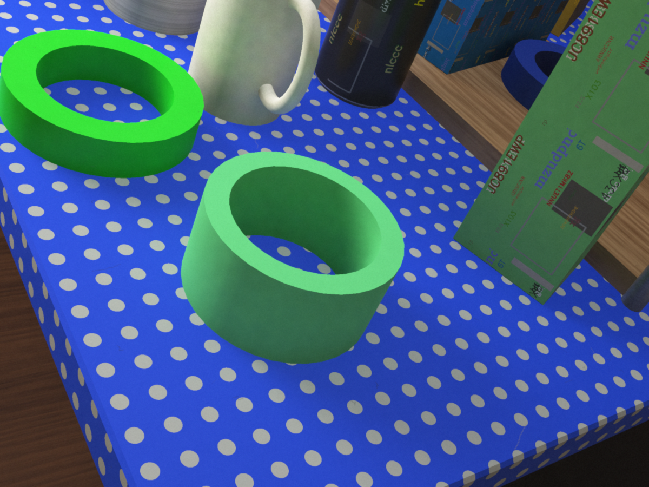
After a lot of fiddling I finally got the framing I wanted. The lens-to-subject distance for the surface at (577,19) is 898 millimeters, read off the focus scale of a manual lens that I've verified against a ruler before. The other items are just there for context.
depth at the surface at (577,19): 898 millimeters
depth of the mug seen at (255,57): 466 millimeters
